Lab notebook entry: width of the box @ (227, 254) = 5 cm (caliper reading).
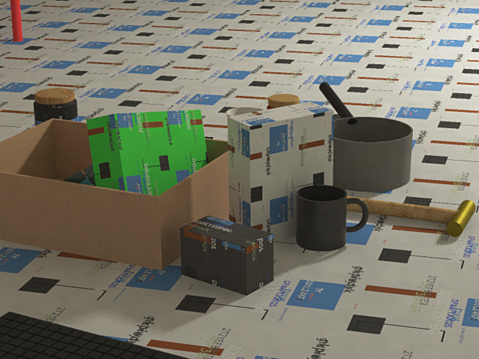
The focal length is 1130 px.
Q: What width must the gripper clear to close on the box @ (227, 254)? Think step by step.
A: Physical span ≈ 5.0 cm (from the question)
No estimate is needed, so the answer is 5.0 cm.
